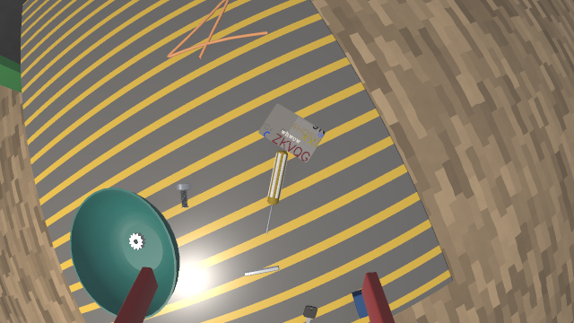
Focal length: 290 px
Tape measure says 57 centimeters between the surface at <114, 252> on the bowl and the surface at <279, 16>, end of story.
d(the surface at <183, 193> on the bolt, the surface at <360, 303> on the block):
35.8 centimeters
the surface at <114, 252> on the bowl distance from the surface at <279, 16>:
57 centimeters
